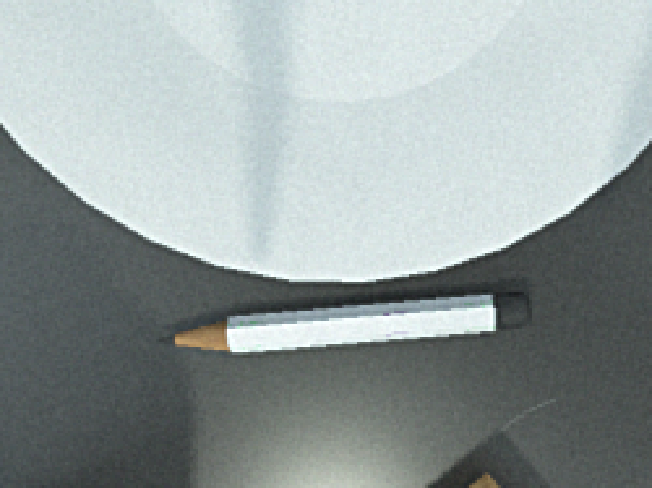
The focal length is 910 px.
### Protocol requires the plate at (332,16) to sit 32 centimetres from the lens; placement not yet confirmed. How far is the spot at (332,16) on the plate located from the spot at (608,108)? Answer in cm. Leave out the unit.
6.2

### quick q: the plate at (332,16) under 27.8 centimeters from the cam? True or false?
True.

